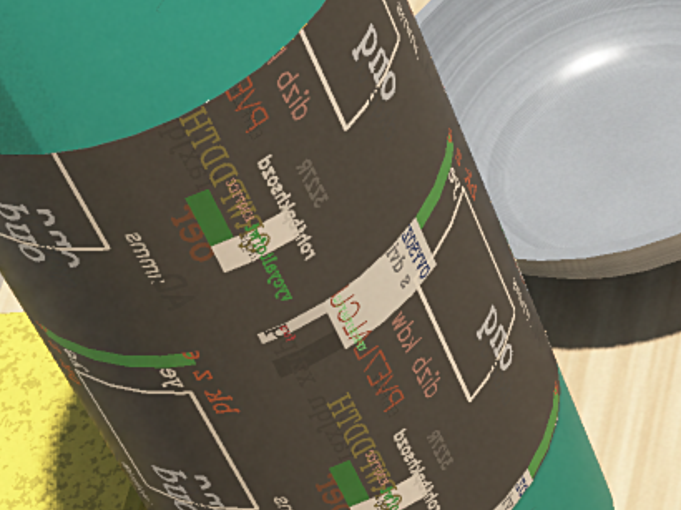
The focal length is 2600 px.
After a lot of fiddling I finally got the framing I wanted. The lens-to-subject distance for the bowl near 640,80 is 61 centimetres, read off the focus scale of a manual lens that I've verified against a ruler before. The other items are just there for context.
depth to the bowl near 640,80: 61 centimetres
